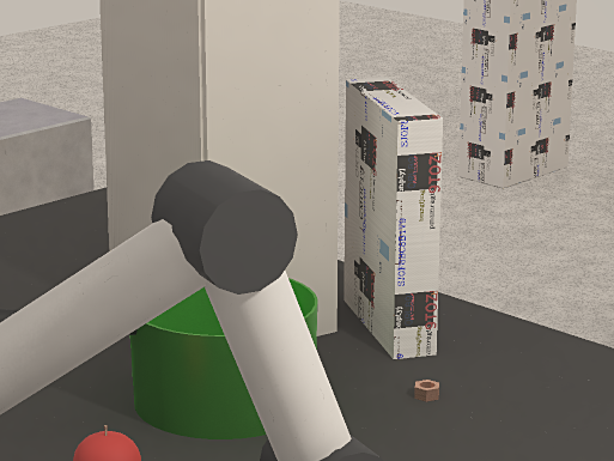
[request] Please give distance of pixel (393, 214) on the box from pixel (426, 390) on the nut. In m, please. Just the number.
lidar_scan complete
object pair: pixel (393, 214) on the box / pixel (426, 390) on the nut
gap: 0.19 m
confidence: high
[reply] 0.19
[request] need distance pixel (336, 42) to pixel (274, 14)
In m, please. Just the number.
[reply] 0.08
